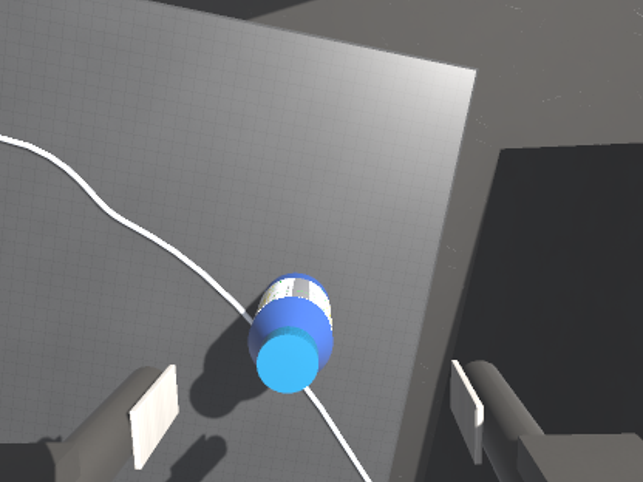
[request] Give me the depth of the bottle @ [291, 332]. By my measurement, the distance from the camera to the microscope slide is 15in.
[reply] roughly 10.3in
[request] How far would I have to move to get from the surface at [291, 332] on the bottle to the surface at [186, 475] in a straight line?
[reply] roughly 7.4in
